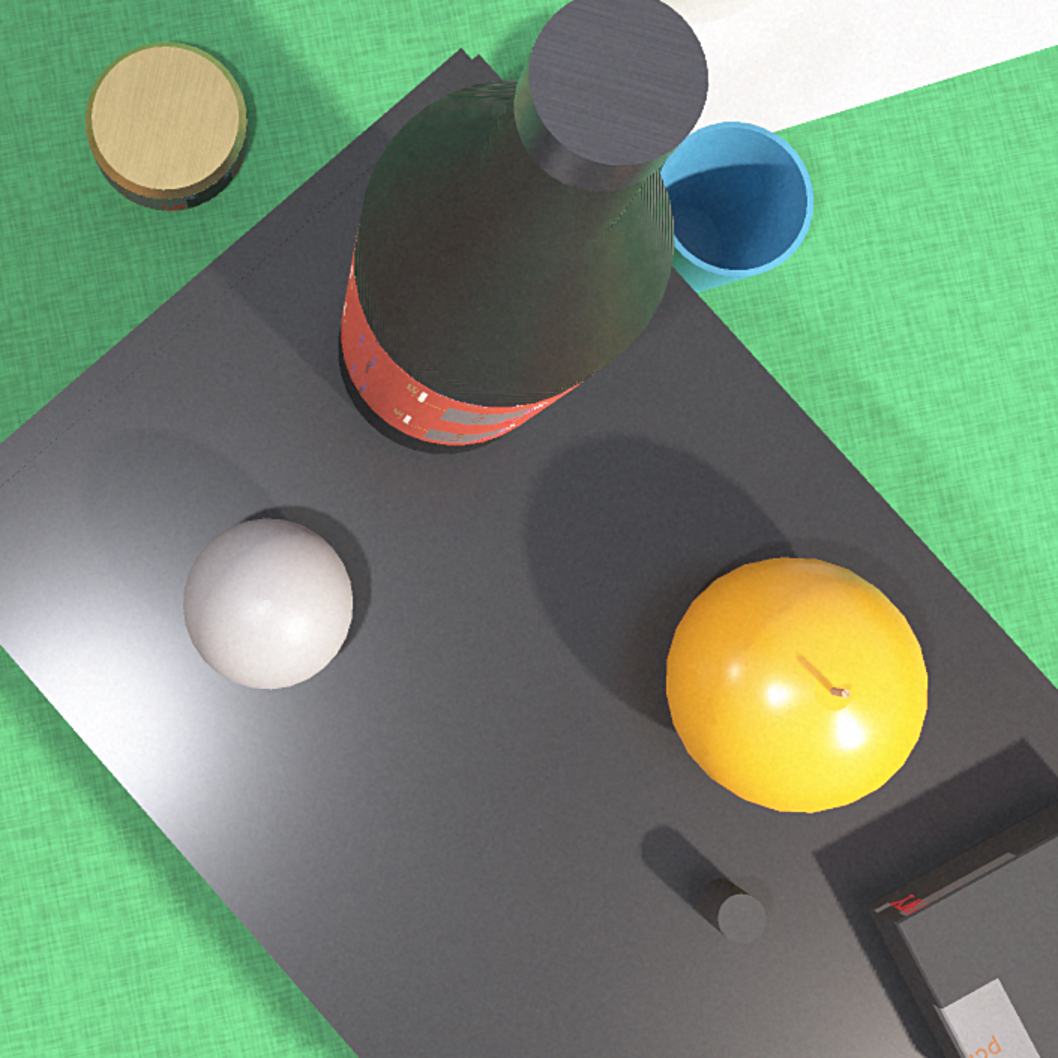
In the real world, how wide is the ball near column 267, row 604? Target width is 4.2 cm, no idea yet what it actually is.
5.5 cm
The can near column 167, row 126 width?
8.4 cm
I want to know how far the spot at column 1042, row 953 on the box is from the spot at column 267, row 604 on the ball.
28.6 cm
